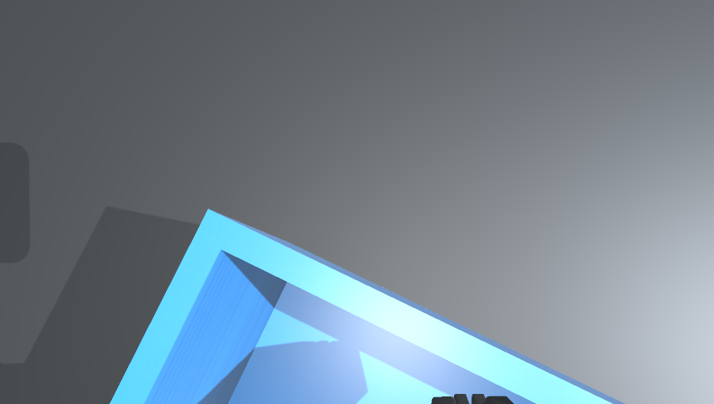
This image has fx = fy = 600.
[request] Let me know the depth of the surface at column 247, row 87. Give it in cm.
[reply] around 15.9 cm
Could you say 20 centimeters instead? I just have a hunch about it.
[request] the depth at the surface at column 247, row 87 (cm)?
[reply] around 15.9 cm
